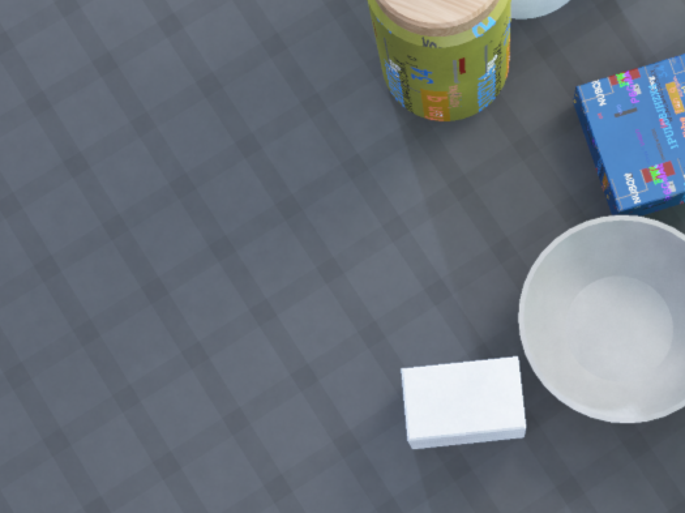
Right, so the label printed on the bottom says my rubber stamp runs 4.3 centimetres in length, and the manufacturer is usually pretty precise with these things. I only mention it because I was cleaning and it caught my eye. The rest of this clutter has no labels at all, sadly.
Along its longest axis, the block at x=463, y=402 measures 6.6 centimetres.
